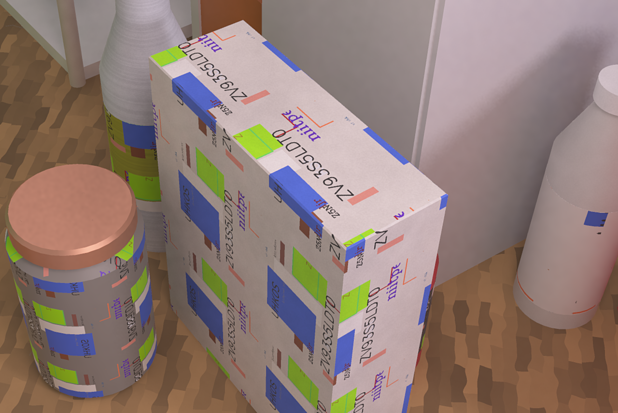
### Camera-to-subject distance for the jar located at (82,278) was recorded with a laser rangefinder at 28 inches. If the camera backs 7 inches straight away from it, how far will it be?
35 inches

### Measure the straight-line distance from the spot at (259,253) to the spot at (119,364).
7 inches

